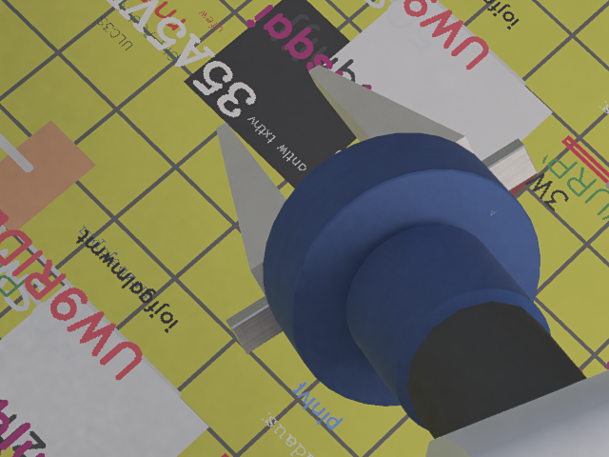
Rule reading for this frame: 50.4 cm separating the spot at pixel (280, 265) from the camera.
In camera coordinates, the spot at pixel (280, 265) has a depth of 50.4 cm.
